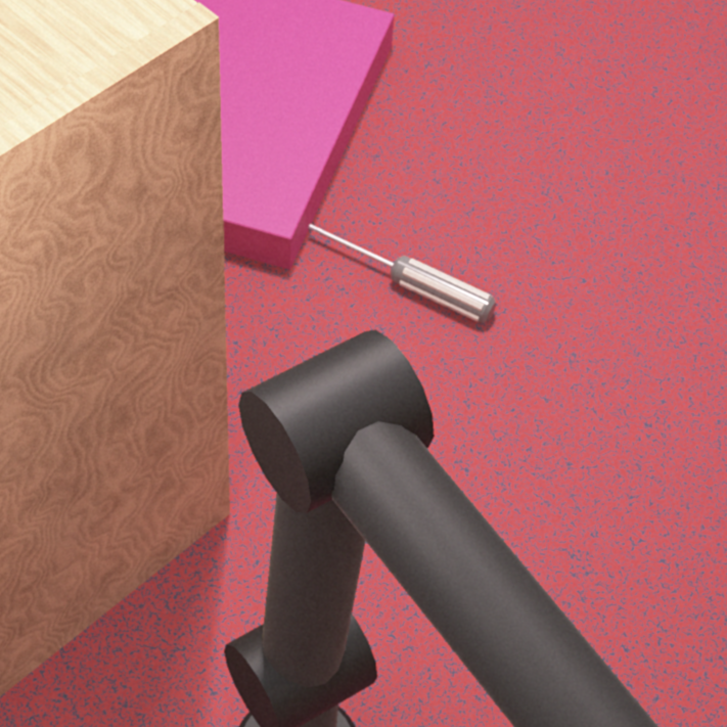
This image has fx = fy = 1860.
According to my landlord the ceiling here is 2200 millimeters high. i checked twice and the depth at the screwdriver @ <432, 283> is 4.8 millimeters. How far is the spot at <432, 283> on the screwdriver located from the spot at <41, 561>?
378 millimeters

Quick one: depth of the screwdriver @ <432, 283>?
4.8 millimeters can't be right. It looks like about 1305 millimeters.

